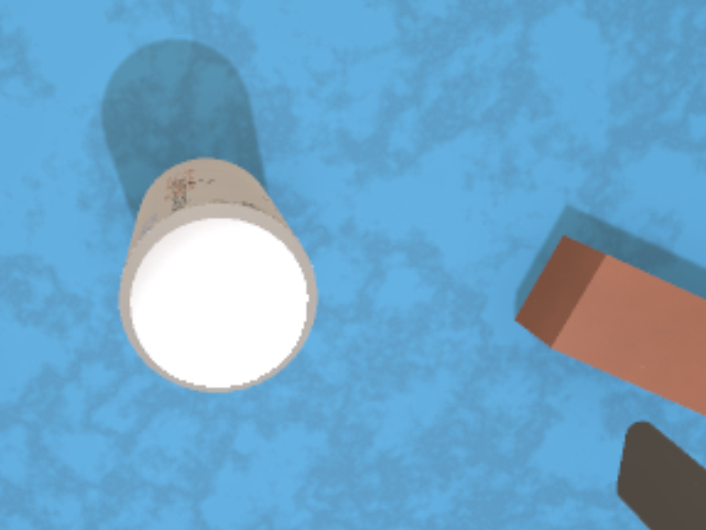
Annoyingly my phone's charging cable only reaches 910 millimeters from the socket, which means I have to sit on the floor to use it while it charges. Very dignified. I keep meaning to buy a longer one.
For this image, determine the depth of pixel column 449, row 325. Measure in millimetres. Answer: 392 millimeters
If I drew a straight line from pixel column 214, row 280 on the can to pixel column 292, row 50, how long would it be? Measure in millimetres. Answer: 149 millimeters
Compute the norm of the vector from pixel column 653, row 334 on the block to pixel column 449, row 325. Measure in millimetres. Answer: 88 millimeters
